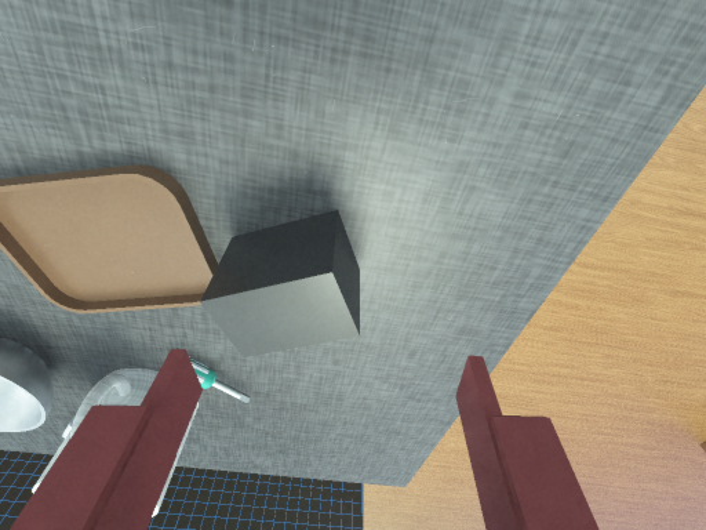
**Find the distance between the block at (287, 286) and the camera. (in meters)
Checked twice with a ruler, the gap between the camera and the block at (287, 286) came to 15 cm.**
0.15 m

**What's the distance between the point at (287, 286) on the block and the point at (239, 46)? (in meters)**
0.098 m

